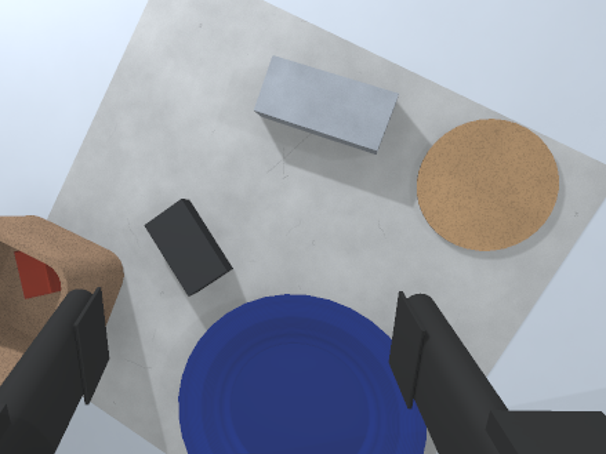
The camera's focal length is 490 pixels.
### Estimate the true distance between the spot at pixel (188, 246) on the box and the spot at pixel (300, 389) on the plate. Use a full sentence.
In the real scene, the spot at pixel (188, 246) on the box and the spot at pixel (300, 389) on the plate are separated by 15.4 cm, point to point.

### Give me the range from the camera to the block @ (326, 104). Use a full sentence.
The camera is separated from the block @ (326, 104) by 38.5 cm.

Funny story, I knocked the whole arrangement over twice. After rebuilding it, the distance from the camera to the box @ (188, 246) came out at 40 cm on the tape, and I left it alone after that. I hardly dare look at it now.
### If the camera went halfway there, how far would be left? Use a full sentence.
That would be 20 cm.

